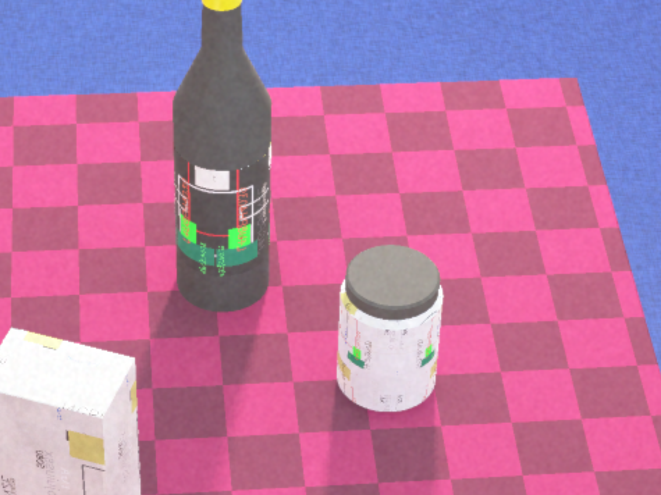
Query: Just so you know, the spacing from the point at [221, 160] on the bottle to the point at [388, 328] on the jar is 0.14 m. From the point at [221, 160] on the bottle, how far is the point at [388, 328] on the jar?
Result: 0.14 m
